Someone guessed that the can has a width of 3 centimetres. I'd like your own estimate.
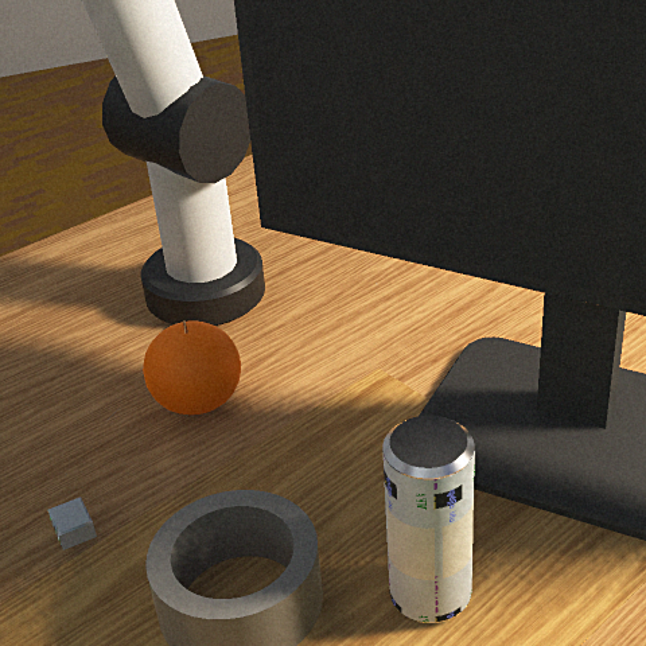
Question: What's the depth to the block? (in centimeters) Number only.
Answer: 72.3

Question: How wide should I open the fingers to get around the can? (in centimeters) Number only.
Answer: 5.1

